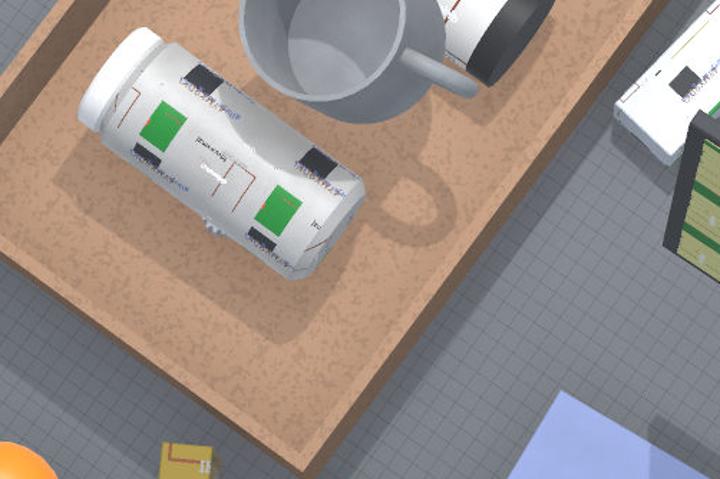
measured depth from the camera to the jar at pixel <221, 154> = 2.13m
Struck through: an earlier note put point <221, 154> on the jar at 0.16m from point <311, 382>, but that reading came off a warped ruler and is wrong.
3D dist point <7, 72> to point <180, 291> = 0.16m
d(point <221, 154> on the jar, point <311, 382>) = 0.15m
